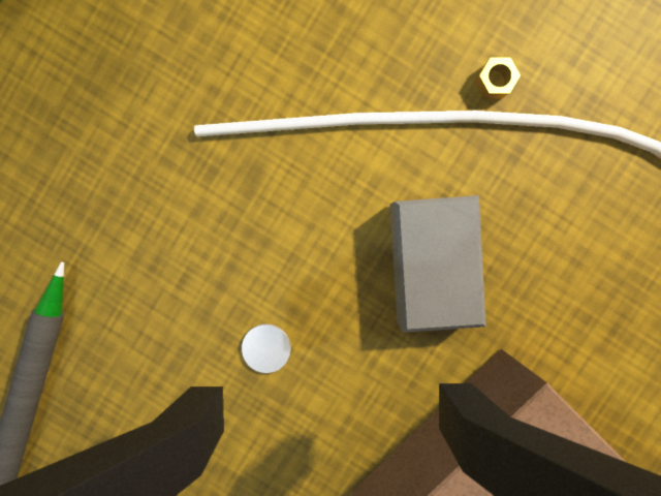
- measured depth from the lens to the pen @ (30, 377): 15.5 centimeters
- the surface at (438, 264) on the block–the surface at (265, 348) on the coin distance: 7.5 centimeters
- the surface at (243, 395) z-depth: 16.4 centimeters
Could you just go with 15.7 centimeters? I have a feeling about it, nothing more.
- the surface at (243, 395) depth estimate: 16.4 centimeters
